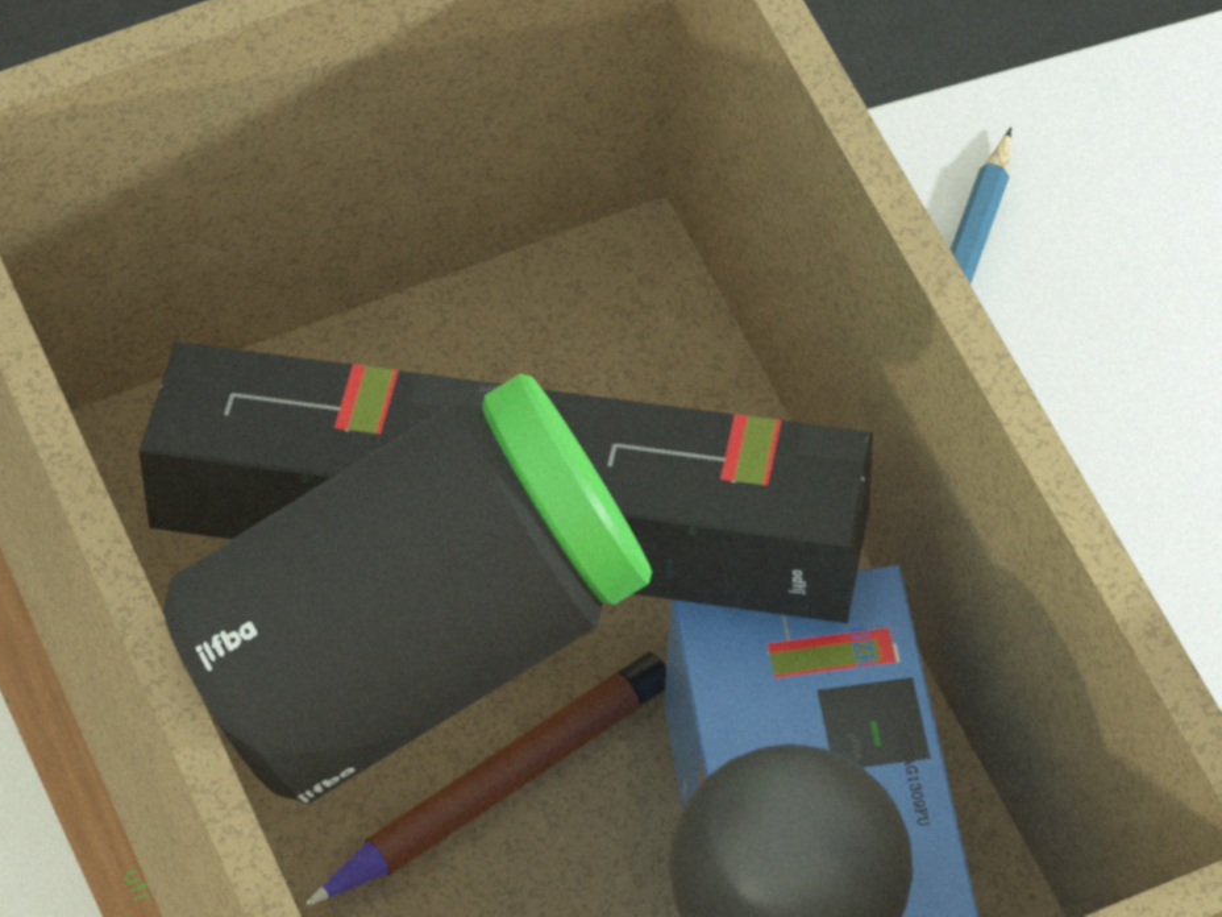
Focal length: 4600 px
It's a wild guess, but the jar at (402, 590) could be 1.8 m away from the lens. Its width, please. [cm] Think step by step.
Depth ≈ 123.3 cm
Opposite edges: (332, 477), (471, 703)
Size in the image = √((471 − 332)² + (703 − 477)²) = 265 px
True size = depth × size in the image / focal length = 123.3 × 265 / 4600 = 7.1 cm
